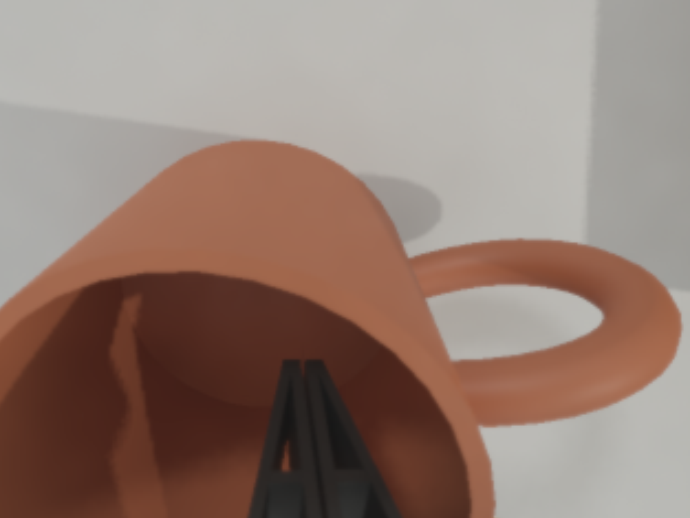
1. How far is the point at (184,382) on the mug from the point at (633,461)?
5.1 inches.
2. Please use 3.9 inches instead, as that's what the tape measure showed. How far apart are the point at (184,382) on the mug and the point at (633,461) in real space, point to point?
3.9 inches.
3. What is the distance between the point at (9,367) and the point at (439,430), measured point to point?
2.2 inches.
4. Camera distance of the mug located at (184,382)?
4.6 inches.
